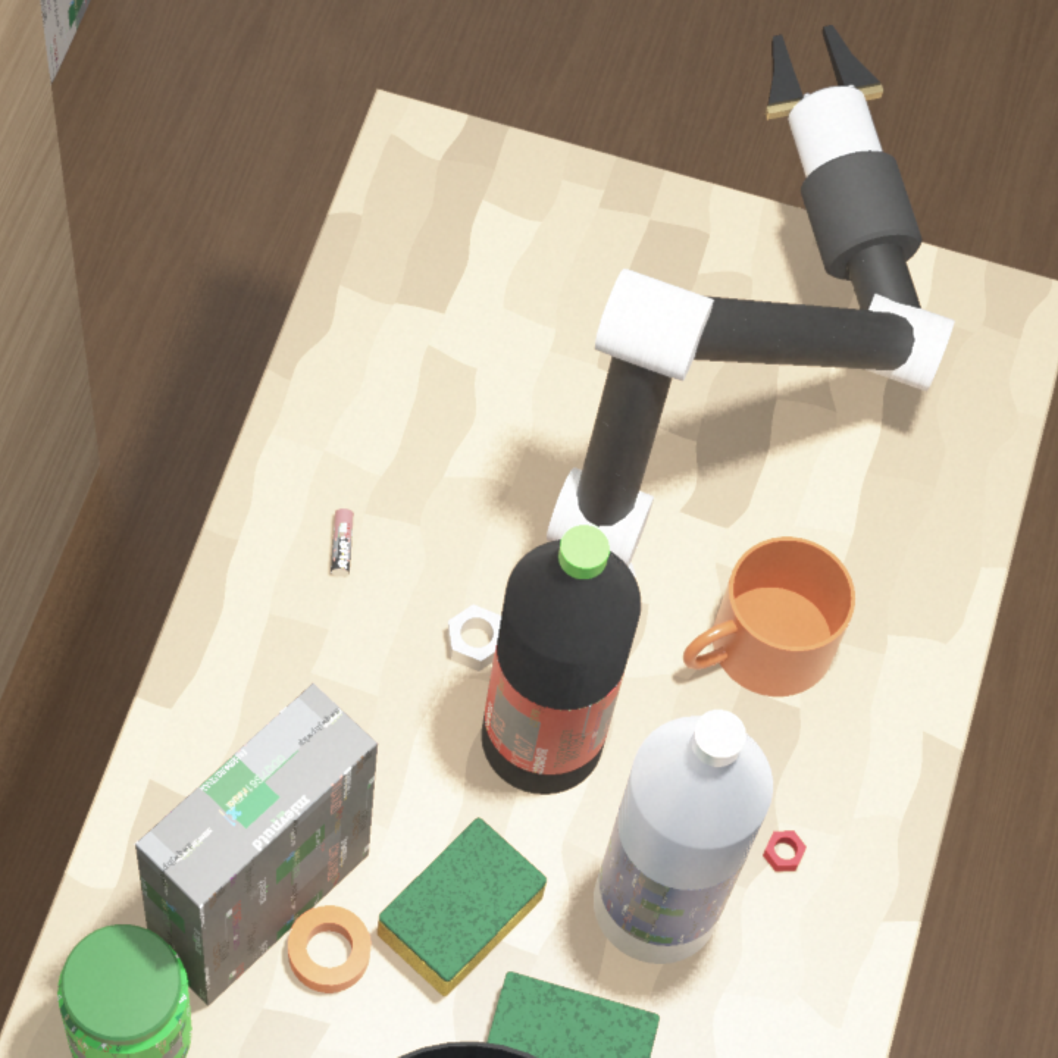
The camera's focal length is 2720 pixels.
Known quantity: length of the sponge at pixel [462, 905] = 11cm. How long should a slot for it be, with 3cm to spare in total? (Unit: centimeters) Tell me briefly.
That would be 14cm.
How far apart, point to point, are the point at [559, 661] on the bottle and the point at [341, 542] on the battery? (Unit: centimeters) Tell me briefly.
It comes to 32cm.
